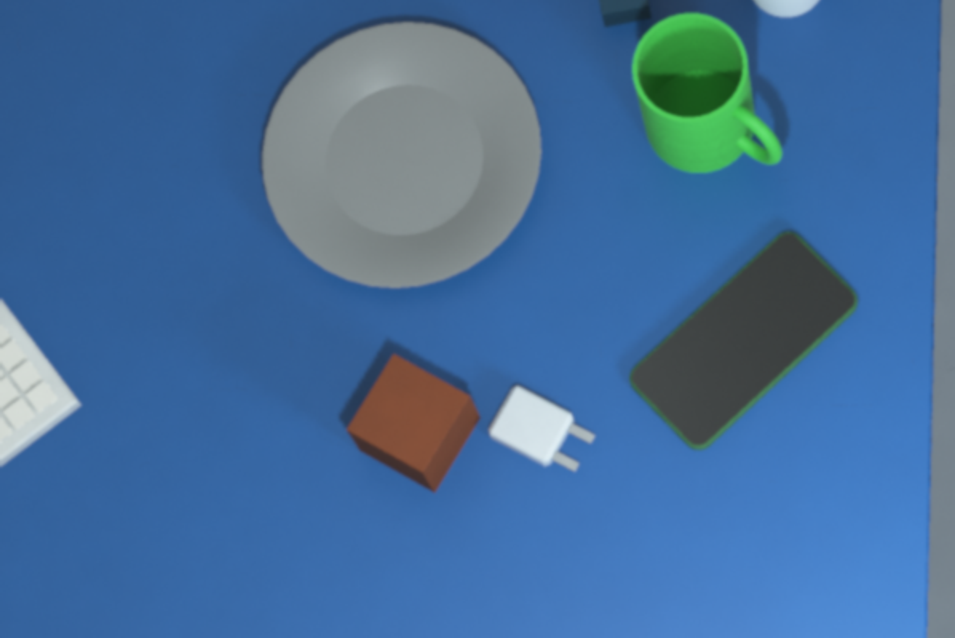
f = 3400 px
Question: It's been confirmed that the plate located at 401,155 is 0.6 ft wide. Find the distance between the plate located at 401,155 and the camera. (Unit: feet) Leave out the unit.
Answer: 7.4

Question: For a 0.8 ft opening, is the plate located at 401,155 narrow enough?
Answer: Yes

